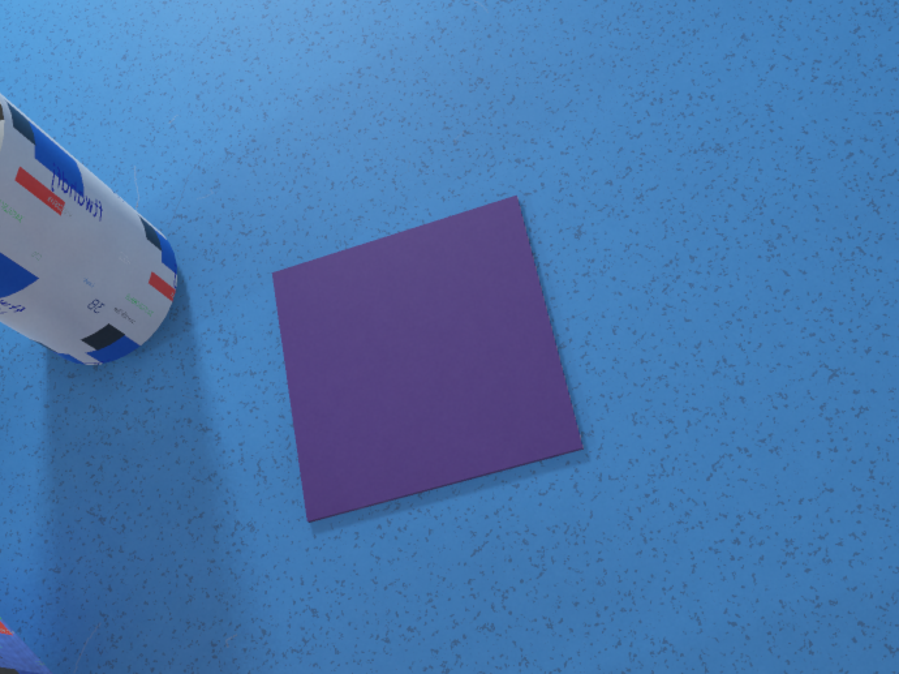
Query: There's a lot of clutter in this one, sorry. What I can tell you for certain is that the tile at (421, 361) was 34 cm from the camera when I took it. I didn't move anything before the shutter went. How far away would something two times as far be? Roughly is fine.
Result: 68 cm.
